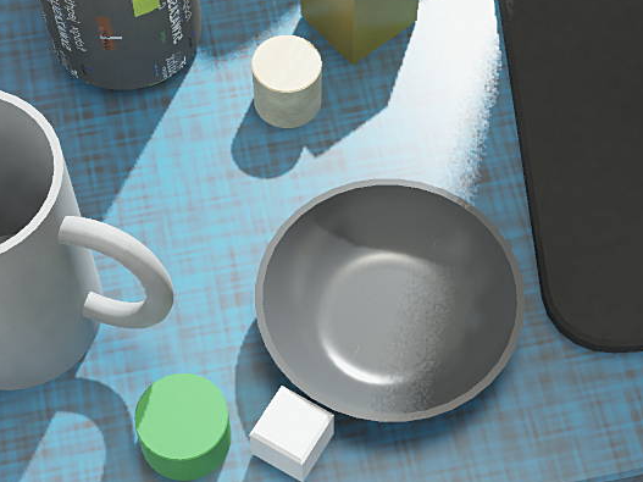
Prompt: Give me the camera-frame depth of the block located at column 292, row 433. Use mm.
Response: ~544 mm.

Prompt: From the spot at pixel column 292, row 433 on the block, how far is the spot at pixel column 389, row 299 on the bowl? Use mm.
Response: ~76 mm.

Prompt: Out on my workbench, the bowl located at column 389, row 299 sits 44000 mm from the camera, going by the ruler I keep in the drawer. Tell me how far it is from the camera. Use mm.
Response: That 44000 mm doesn't fit this picture. I'd estimate 590 mm.

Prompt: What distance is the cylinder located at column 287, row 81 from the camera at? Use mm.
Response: ~610 mm.

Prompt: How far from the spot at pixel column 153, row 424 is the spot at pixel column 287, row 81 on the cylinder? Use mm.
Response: ~155 mm.

